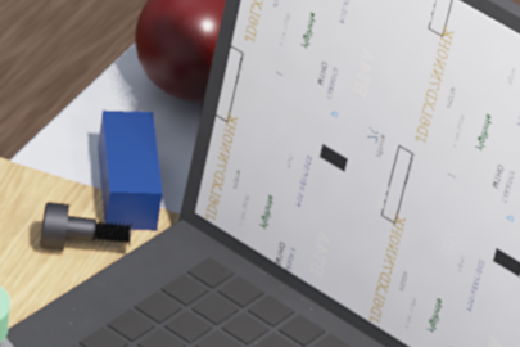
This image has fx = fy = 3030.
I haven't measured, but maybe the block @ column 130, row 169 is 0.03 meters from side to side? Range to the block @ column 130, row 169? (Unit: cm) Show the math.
True span: about 2.9 cm
Edges: (100, 173), (158, 168)
Span in the image = sqrt((158 - 100)^2 + (173 - 168)^2) = 58 px
Distance = focal length * true span / span in the image = 3030 * 2.9 / 58 = 151.5 cm
